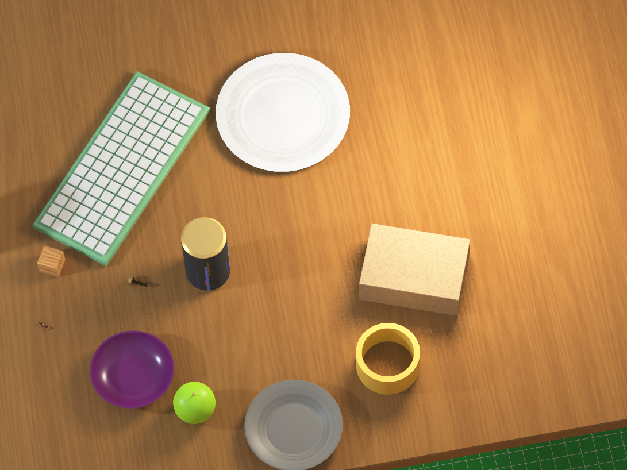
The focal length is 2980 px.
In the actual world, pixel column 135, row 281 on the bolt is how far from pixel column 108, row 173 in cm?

They're about 18 cm apart.

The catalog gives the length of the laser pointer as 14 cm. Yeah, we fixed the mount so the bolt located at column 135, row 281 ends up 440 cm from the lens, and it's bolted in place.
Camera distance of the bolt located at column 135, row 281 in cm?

That's 440 cm.

